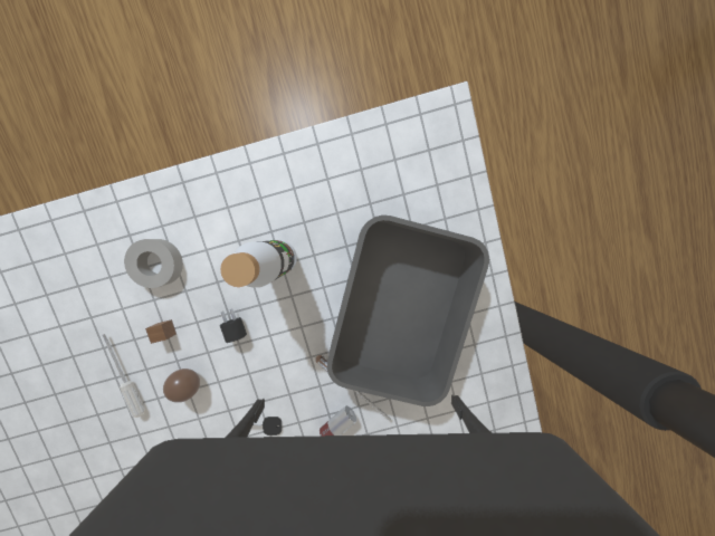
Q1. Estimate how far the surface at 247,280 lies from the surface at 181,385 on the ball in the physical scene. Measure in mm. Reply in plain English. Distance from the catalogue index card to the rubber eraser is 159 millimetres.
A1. The direct distance between the surface at 181,385 on the ball and the surface at 247,280 works out to 225 millimetres.

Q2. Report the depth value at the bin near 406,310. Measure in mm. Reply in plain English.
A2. The bin near 406,310 is at a depth of 388 millimetres.

